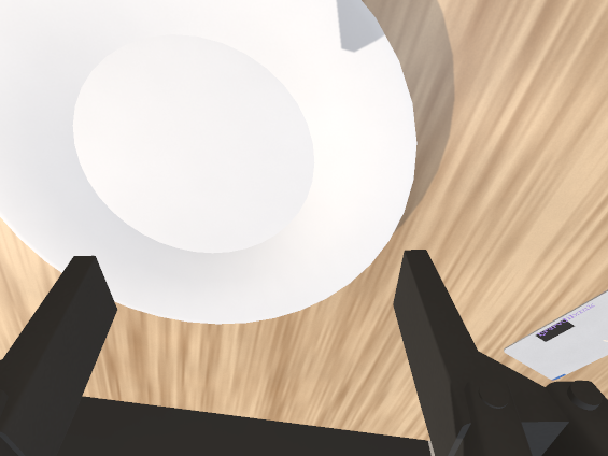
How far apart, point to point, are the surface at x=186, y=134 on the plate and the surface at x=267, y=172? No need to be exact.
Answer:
about 0.04 meters
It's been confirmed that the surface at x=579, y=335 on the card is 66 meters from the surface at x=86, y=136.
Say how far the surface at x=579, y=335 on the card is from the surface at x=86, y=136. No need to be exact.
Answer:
66 meters can't be right. It looks like about 0.29 meters.
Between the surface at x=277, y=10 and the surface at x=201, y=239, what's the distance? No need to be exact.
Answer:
about 0.11 meters
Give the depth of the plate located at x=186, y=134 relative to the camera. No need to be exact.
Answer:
about 0.17 meters
